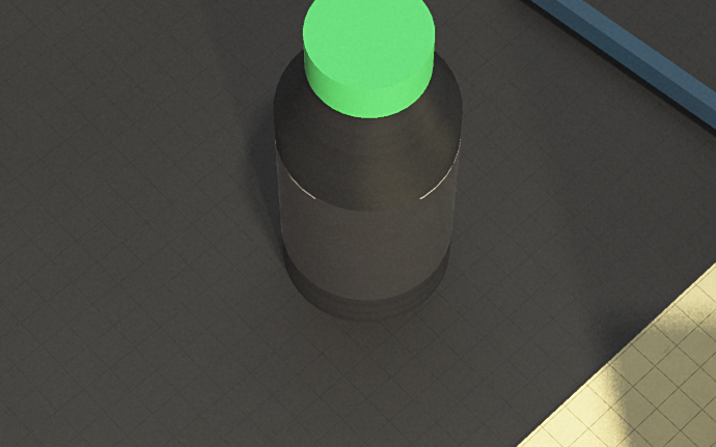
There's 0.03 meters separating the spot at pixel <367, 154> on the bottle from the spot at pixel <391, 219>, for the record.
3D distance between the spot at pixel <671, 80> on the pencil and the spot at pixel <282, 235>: 0.13 meters.
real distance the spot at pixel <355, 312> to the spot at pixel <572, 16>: 0.12 meters.
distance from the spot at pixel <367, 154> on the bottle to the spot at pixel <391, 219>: 0.03 meters.
